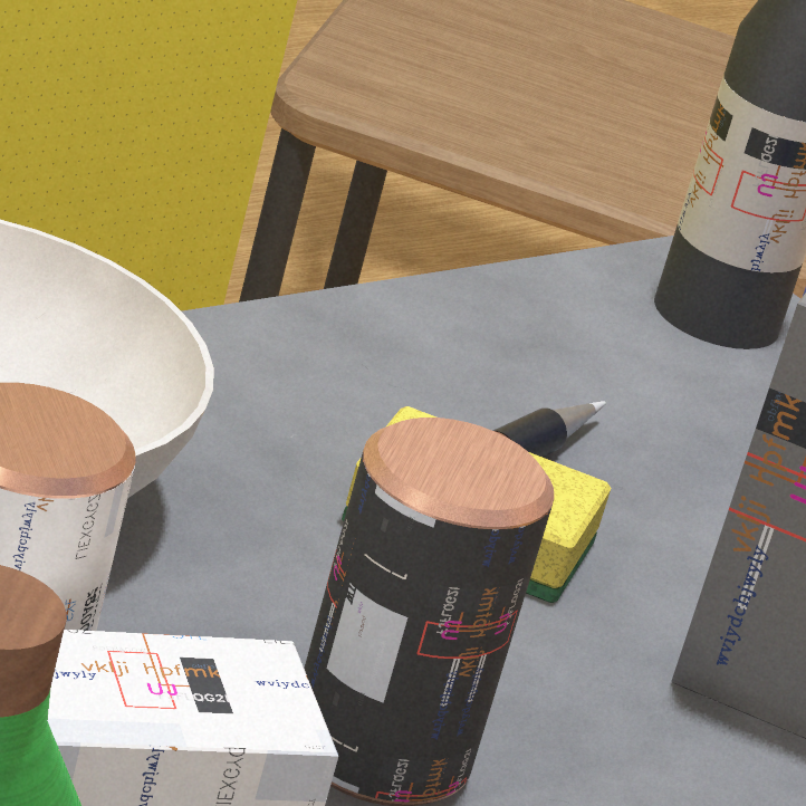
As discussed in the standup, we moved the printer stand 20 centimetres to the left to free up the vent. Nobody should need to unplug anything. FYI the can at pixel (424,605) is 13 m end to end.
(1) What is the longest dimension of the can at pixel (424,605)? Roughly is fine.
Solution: Roughly 13 centimetres. The 13 m figure must have the wrong number or unit.
